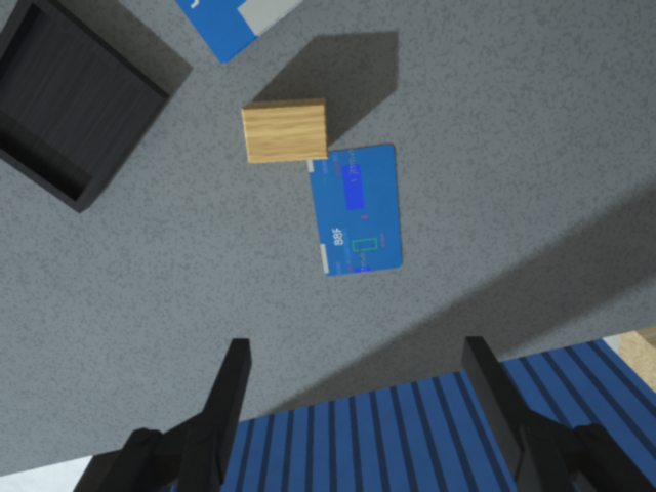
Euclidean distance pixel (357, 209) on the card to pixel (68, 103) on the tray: 18.3cm
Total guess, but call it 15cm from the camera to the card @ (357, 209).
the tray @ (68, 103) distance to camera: 24.7cm
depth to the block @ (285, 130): 22.9cm
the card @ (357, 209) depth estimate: 27.8cm
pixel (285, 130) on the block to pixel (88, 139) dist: 12.4cm
